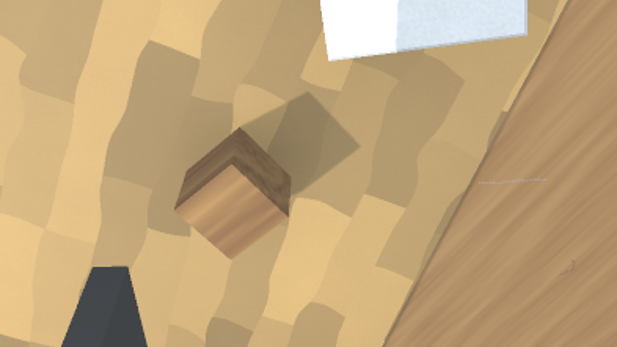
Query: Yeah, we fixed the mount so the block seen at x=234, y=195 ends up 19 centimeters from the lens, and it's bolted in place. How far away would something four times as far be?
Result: 76 centimeters
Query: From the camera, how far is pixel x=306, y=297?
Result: about 23.2 centimeters
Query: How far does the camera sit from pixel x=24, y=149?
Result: about 20.8 centimeters
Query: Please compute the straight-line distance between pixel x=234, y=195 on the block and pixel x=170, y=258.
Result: about 4.7 centimeters
